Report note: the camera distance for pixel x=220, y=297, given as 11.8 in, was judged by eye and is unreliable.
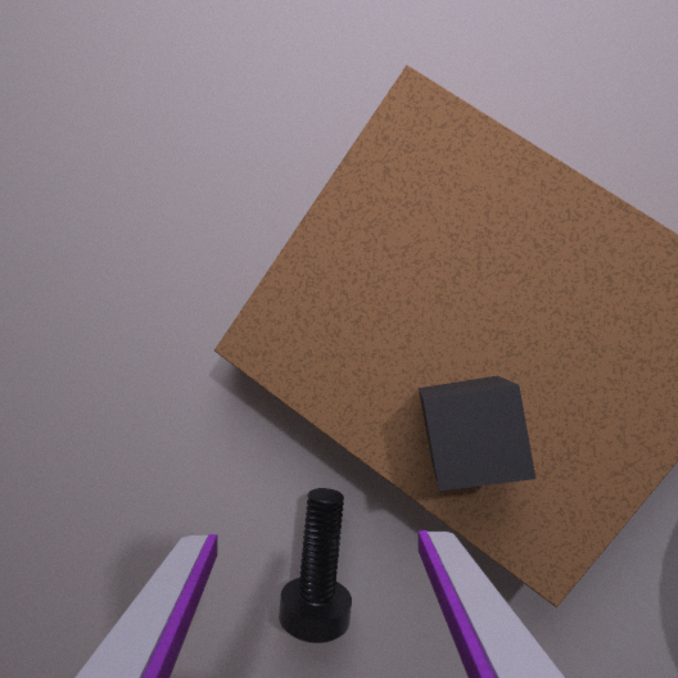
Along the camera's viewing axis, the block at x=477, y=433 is 6.8 in out.
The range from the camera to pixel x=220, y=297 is 10.2 in.
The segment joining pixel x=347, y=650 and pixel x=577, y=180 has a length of 10.8 in.
